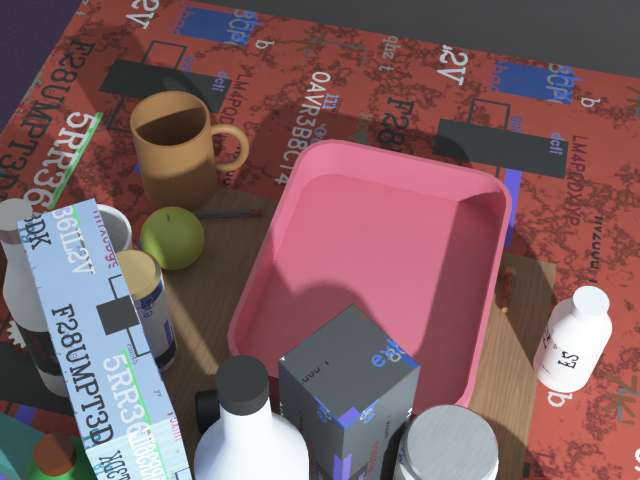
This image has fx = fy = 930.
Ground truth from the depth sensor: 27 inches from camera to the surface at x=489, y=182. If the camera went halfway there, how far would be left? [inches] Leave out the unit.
13.5

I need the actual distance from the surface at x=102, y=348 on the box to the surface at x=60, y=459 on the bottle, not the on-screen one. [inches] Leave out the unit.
4.9

